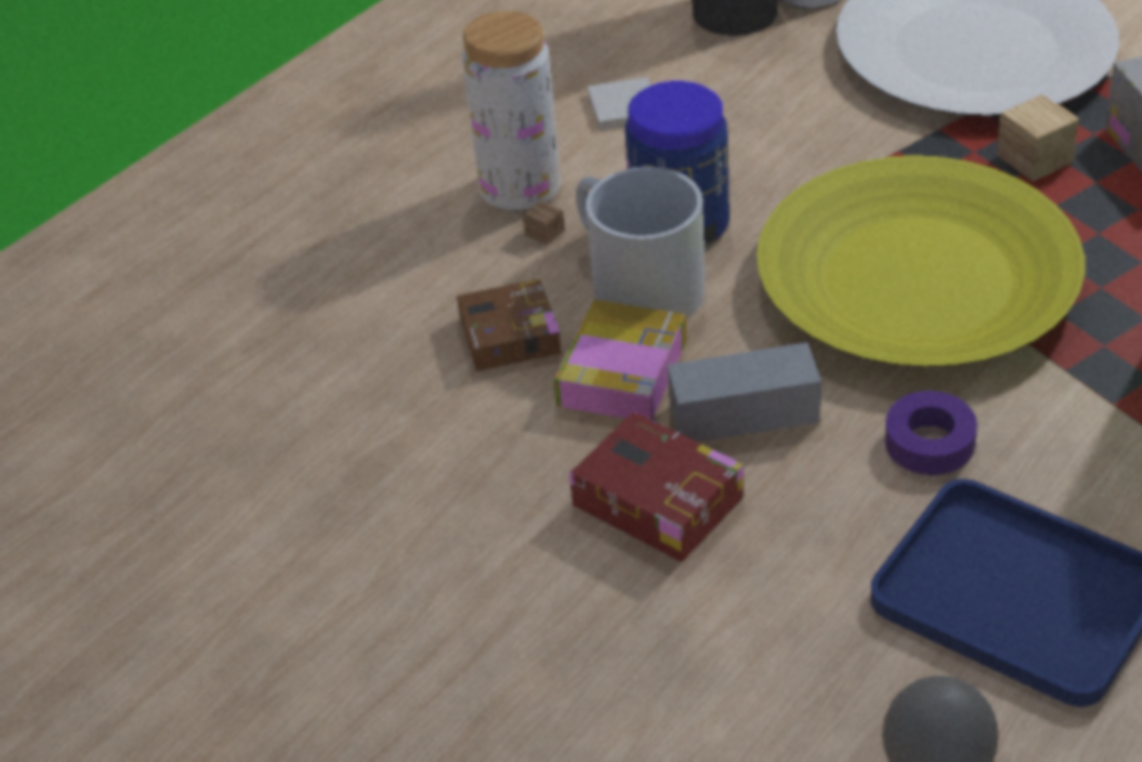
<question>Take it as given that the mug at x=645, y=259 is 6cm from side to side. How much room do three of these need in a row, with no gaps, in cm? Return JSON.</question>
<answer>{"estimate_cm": 18}</answer>
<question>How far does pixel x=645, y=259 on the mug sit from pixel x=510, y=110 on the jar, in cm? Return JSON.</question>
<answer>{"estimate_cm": 13}</answer>
